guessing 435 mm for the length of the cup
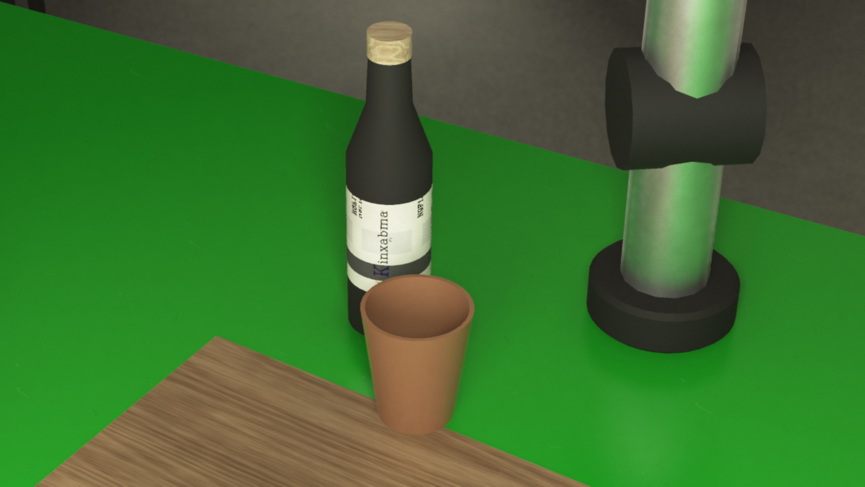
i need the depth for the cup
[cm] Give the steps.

Actual size ~ 10.5 cm
Edges: (411, 274), (437, 429)
Size in pixels = sqrt((437 - 411)**2 + (429 - 274)**2) = 157 px
Focal length ~ 1690 px
Distance from the camera = focal length * actual size / size in pixels = 1690 * 10.5 / 157 = 113.0 cm
